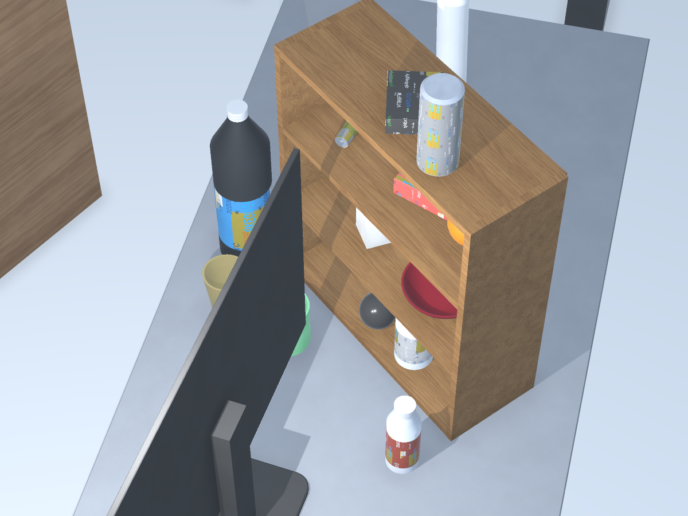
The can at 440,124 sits 1.87 m from the camera.
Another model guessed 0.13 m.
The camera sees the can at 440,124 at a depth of 1.87 m.
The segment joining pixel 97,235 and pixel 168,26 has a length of 0.71 m.
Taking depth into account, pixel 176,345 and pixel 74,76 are 1.15 m apart.
